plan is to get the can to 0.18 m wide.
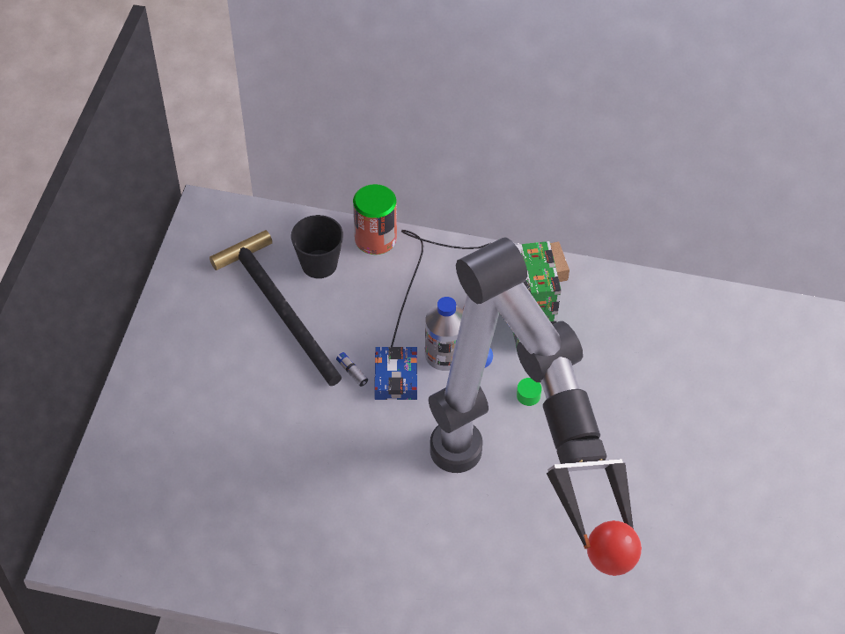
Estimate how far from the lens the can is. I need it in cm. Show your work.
True size ≈ 7.2 cm
Endpoints: (354, 219), (396, 219)
Size in pixels = 396 - 354 = 42 px
Focal length ≈ 1500 px
Depth = focal length * true size / size in pixels = 1500 * 7.2 / 42 = 257.1 cm
